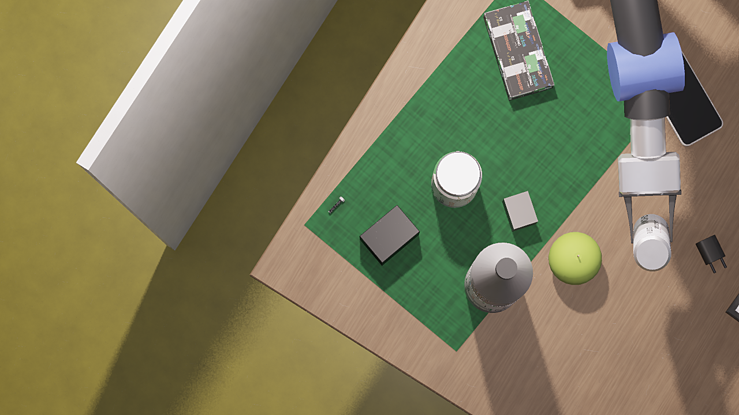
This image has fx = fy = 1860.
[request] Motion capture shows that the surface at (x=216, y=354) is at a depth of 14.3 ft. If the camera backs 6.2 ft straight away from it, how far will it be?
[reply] 20.5 ft
